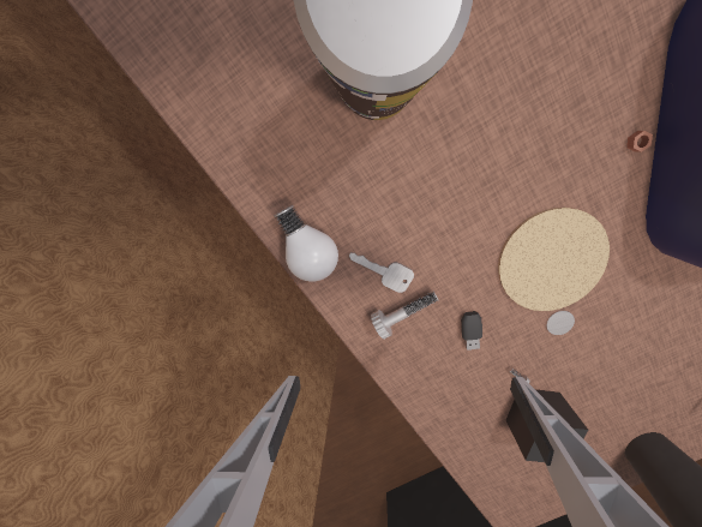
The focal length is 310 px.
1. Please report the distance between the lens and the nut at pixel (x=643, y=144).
about 8 inches
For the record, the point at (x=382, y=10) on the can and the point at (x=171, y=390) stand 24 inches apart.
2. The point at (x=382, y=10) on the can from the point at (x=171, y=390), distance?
24 inches
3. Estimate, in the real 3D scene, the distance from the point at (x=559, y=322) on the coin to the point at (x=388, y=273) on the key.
about 7 inches
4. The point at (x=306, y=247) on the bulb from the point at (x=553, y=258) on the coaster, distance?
about 8.5 inches
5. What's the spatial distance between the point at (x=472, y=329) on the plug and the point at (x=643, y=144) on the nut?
about 8.1 inches
